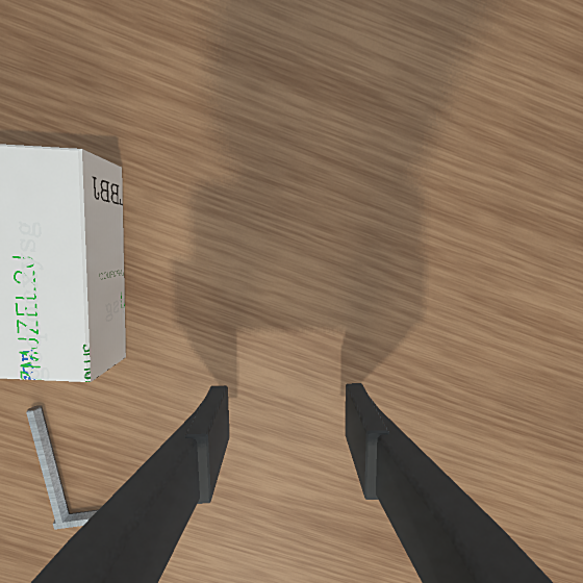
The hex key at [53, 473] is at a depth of 14.4 cm.
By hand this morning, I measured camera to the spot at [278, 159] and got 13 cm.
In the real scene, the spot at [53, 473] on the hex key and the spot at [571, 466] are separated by 23.4 cm, point to point.
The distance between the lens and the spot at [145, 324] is 13.9 cm.
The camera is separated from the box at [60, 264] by 10.8 cm.
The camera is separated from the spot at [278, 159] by 13 cm.
